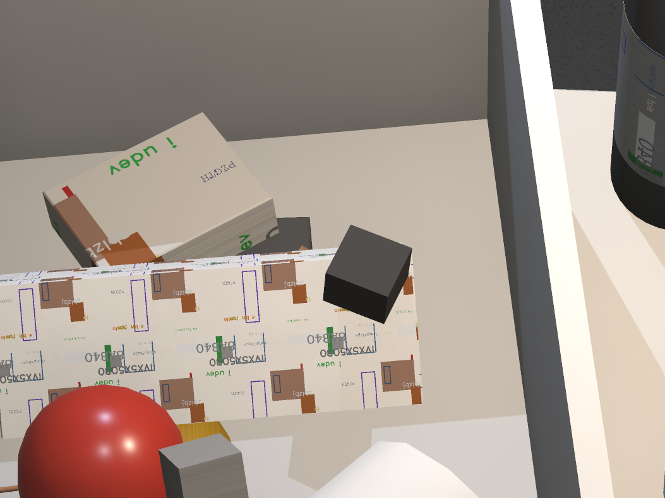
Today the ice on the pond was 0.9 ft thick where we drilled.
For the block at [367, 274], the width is 0.1 ft.
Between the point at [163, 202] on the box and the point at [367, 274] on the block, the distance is 0.6 ft.
